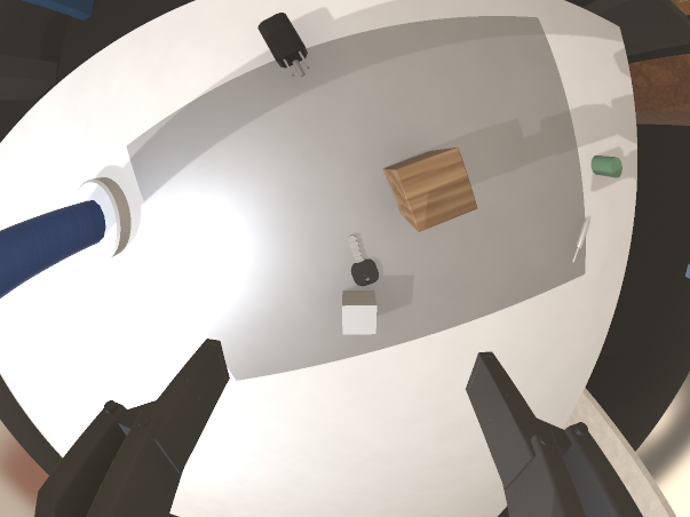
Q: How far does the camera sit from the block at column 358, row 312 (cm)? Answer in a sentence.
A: The camera is separated from the block at column 358, row 312 by 22.9 cm.
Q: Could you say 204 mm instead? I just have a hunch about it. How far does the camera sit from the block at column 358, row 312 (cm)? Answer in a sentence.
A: The camera sees the block at column 358, row 312 at a depth of 22.9 cm.
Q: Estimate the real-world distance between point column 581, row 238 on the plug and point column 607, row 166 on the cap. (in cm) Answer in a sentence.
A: Measured in 3D, the distance from point column 581, row 238 on the plug to point column 607, row 166 on the cap is 8.2 cm.
